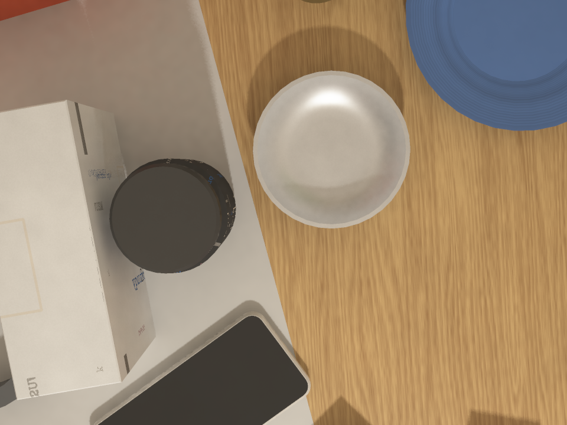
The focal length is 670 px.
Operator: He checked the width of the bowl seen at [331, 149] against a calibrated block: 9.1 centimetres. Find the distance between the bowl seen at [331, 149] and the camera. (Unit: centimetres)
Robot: The depth is 40.8 centimeters.
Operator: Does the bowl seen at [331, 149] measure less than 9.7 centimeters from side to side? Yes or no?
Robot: Yes.
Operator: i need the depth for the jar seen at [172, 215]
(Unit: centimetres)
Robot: Depth: 33.3 centimeters.
